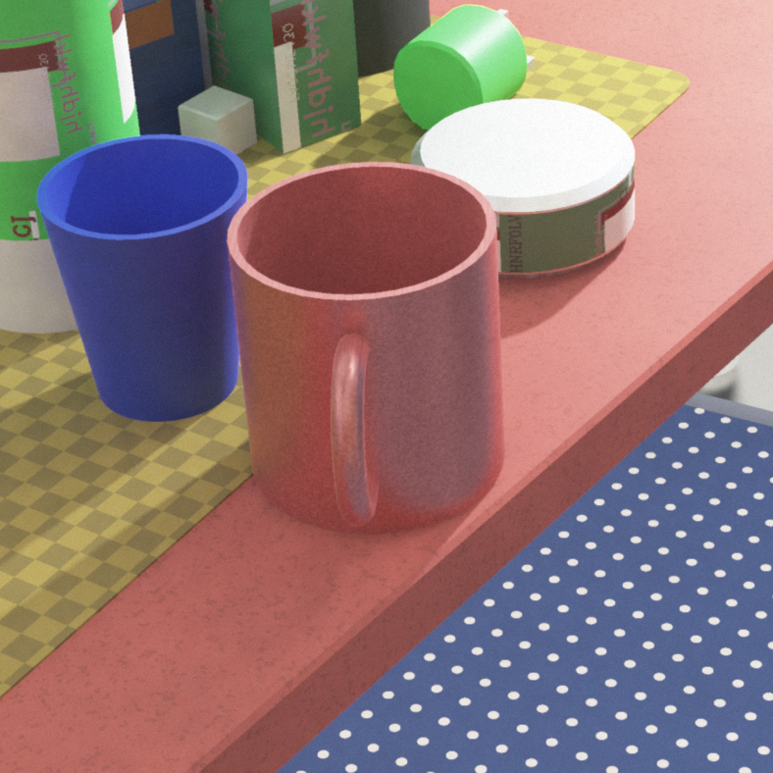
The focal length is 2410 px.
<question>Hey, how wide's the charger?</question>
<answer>about 0.039 m</answer>
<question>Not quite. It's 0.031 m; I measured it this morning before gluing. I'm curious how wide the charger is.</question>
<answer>0.031 m</answer>
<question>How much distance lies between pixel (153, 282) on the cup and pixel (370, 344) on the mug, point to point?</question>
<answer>about 0.076 m</answer>
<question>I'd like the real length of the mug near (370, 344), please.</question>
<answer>about 0.098 m</answer>
